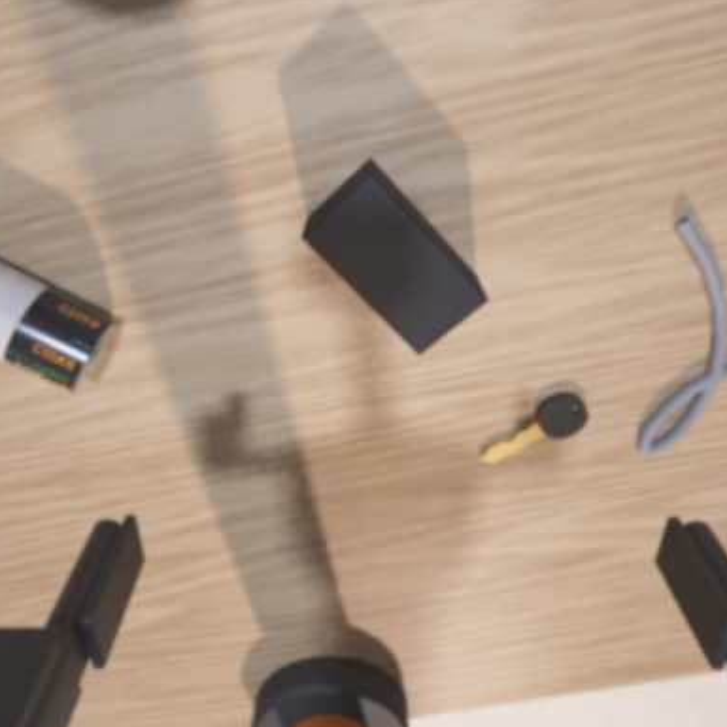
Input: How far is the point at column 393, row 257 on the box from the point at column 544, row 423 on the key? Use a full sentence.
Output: A string stretched from the point at column 393, row 257 on the box to the point at column 544, row 423 on the key would measure 114 mm.
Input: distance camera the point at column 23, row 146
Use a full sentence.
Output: Measured from the camera, the point at column 23, row 146 is 231 mm away.
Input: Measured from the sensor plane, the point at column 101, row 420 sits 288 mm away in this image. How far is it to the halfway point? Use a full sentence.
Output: It works out to 144 mm.
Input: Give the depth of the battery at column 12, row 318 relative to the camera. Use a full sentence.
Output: Along the camera's viewing axis, the battery at column 12, row 318 is 231 mm out.
